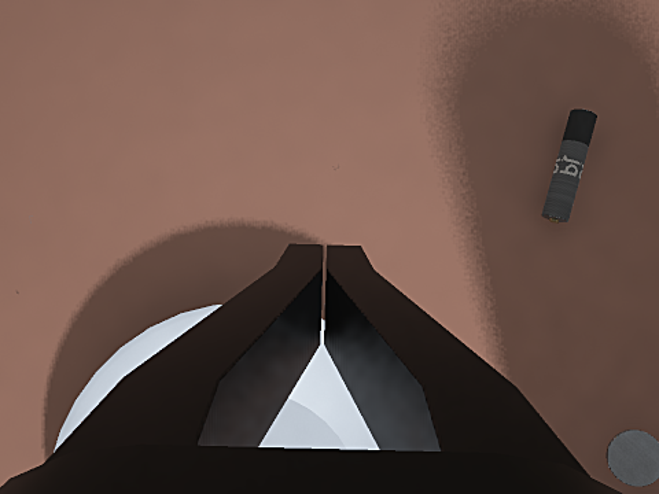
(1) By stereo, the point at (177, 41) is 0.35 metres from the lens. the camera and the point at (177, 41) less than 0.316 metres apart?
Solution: No.
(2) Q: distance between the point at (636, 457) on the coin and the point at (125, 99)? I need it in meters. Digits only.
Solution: 0.298
